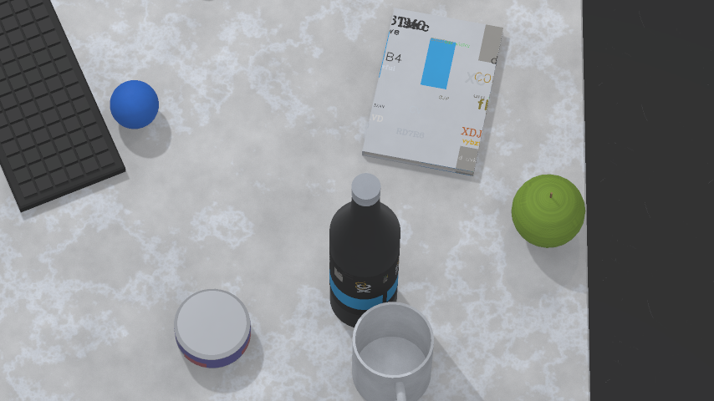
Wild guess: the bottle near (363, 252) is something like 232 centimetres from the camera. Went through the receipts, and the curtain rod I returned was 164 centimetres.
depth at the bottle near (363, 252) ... 282 centimetres
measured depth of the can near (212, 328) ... 296 centimetres
